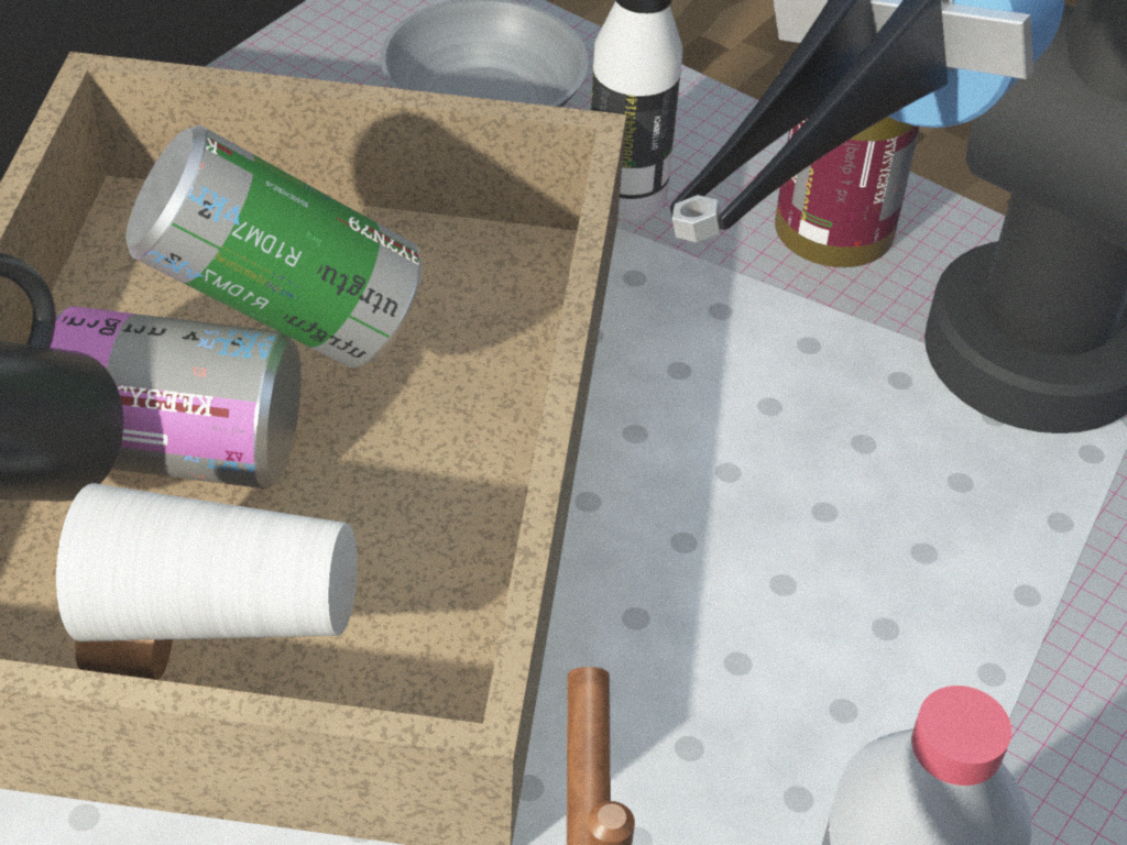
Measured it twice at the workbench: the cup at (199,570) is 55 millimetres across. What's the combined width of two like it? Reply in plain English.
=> Going by the figure you gave, it's 110 millimetres.
